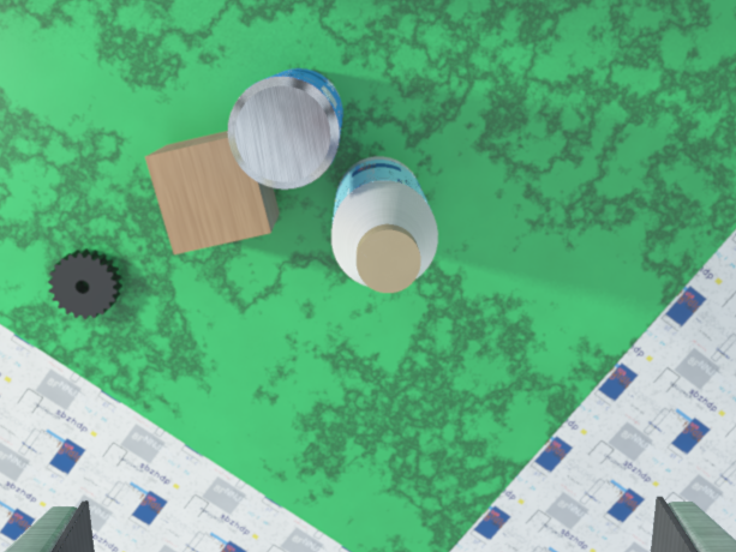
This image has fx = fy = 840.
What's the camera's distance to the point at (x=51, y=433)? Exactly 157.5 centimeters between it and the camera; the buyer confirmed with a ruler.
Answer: The camera is 157.5 centimeters from the point at (x=51, y=433).
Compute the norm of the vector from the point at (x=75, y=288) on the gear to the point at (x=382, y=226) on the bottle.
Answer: It comes to 24.7 centimeters.
